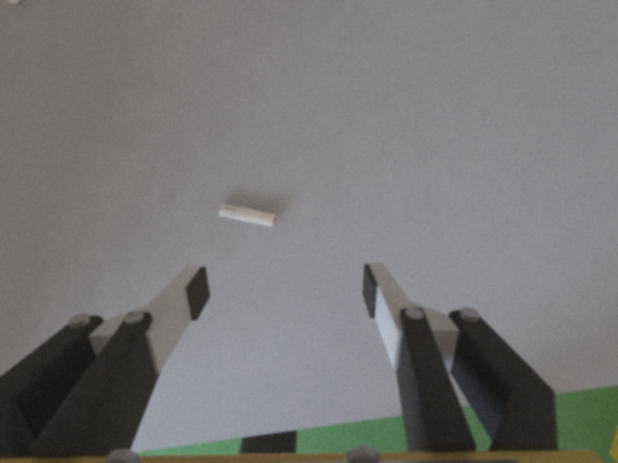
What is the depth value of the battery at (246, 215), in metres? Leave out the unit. 0.23
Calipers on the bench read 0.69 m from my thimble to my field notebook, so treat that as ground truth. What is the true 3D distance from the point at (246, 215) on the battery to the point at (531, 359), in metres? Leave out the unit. 0.33
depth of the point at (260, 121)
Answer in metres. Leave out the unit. 0.21
